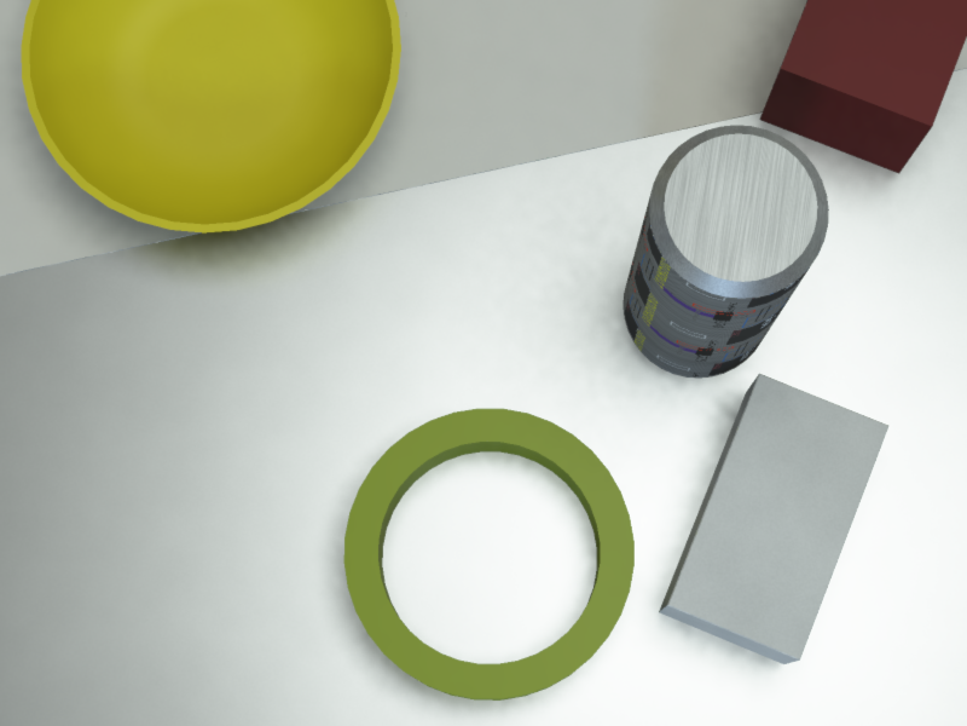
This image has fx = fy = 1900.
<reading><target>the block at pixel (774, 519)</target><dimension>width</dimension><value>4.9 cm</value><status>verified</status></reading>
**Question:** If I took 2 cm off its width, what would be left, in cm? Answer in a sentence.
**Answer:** That would be 2.9 cm.

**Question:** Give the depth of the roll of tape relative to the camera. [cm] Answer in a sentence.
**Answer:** The distance from the camera to the roll of tape is 66.1 cm.

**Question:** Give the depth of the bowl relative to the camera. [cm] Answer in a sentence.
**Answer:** Along the camera's viewing axis, the bowl is 70.7 cm out.

